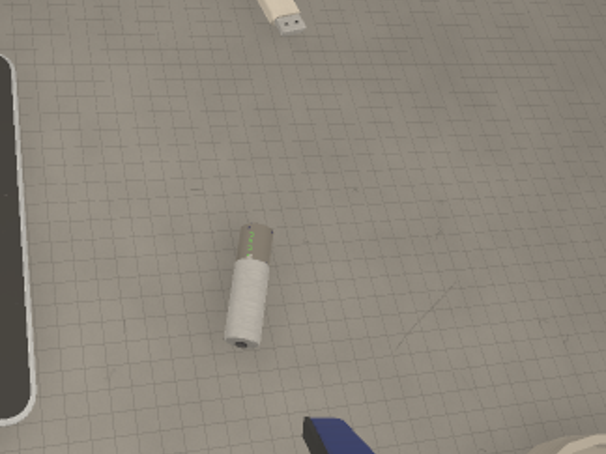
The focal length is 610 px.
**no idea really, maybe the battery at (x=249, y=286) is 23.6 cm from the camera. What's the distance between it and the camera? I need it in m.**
about 0.249 metres

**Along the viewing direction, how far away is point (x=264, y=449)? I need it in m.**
about 0.241 metres

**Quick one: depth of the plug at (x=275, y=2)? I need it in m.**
about 0.321 metres

